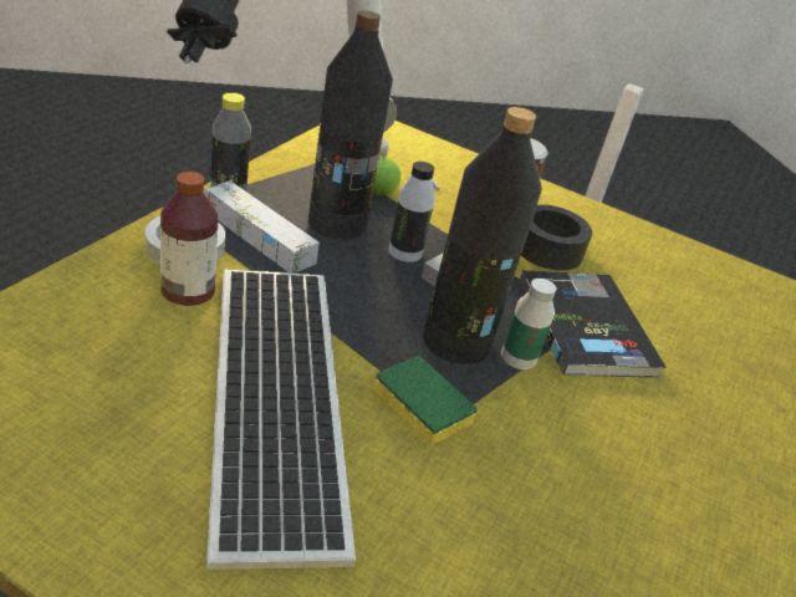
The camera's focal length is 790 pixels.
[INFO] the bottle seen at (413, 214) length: 0.145 m
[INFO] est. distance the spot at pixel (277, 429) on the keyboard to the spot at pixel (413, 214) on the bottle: 0.398 m
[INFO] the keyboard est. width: 0.128 m
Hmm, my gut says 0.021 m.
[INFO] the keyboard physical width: 0.128 m
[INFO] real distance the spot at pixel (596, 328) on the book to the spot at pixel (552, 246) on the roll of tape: 0.165 m
